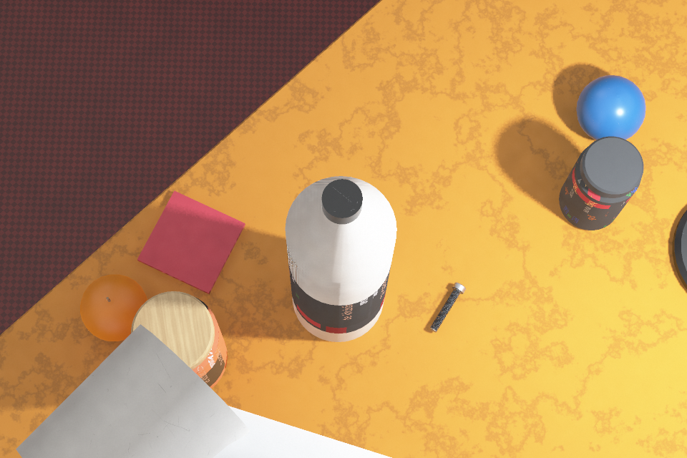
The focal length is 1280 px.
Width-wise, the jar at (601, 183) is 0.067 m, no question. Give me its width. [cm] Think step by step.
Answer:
True span = 6.7 cm, as given
No estimate is needed, so the answer is 6.7 cm.
